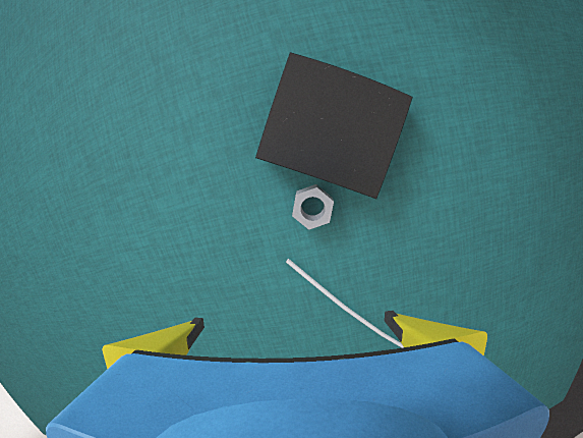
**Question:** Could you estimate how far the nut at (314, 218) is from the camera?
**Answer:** 24.9 centimetres

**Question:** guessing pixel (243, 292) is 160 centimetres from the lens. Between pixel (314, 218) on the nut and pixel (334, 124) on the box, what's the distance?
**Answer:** 8.2 centimetres

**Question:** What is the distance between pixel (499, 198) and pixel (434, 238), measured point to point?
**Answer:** 8.4 centimetres

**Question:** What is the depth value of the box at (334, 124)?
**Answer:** 21 centimetres

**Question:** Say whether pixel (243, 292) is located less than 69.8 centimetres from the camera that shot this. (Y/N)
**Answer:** Y

